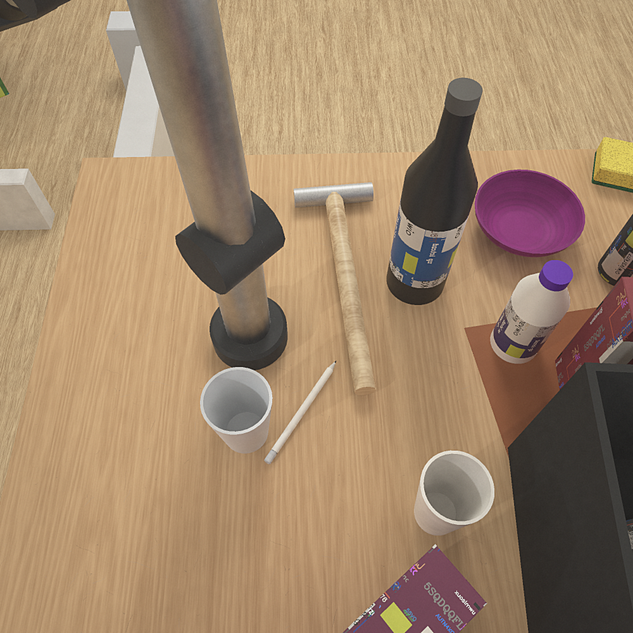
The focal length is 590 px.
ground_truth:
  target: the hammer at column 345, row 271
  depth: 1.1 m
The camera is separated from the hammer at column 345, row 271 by 1.1 m.
